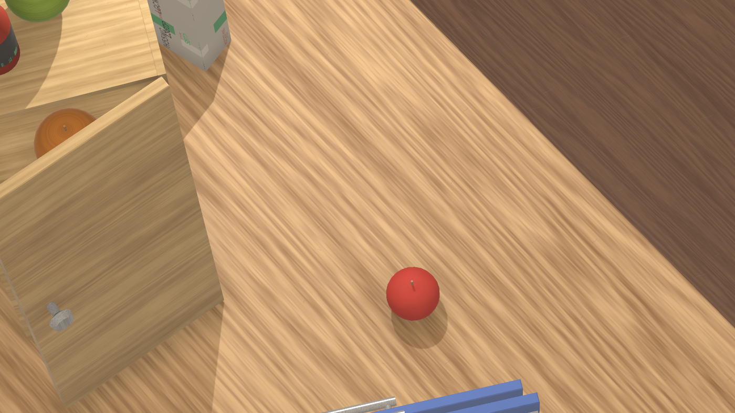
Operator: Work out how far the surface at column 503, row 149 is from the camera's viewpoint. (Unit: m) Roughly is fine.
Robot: 3.3 m
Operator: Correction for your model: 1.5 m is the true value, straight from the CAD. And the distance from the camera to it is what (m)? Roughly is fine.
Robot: 1.5 m
